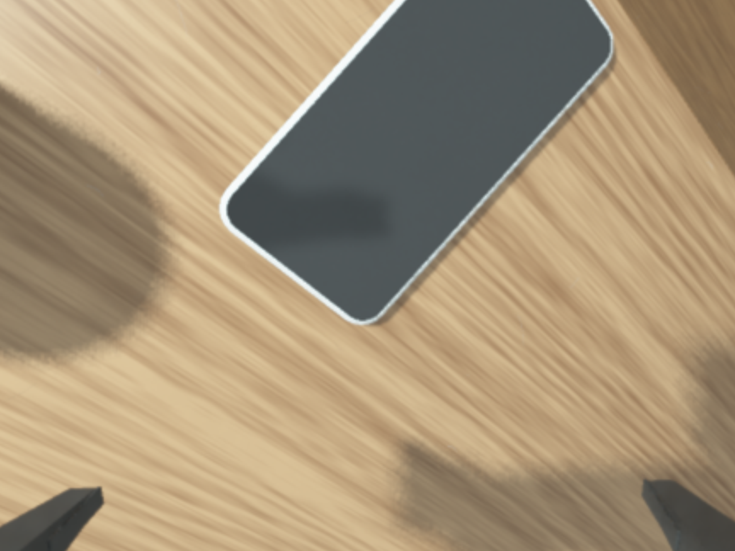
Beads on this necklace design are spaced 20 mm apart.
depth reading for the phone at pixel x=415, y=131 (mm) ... 202
